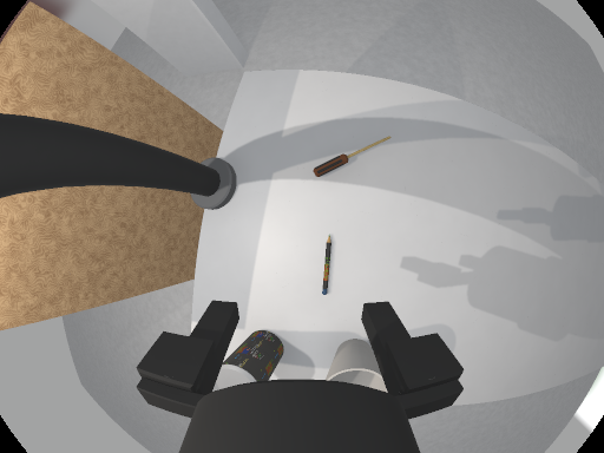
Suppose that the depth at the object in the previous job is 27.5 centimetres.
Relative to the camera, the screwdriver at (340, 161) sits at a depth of 30.8 centimetres.
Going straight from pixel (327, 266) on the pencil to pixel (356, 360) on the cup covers 14 centimetres.
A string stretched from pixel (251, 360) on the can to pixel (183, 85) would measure 215.2 centimetres.
